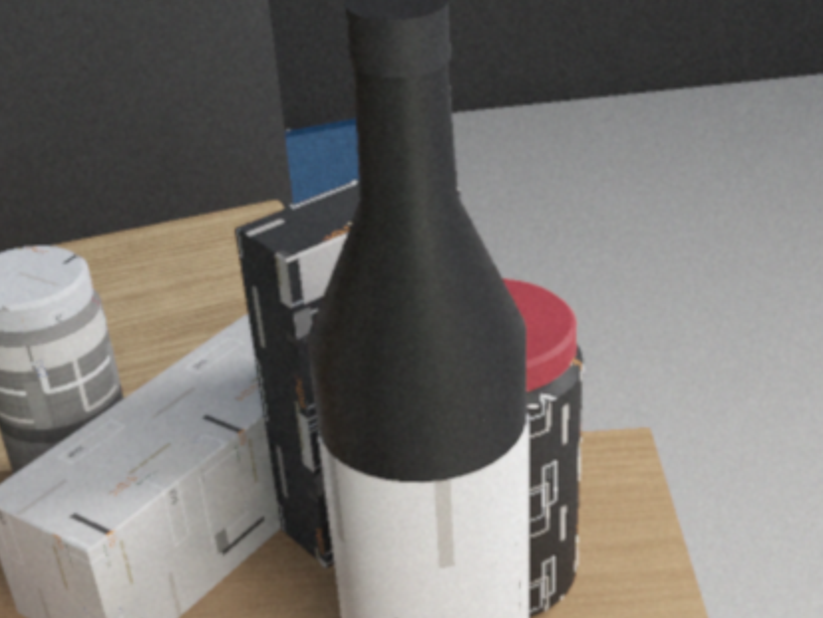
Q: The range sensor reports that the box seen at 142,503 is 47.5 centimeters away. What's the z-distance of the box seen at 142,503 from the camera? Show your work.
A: Depth ≈ 47.5 cm (given)
No estimate is needed, so the answer is 47.5 cm.
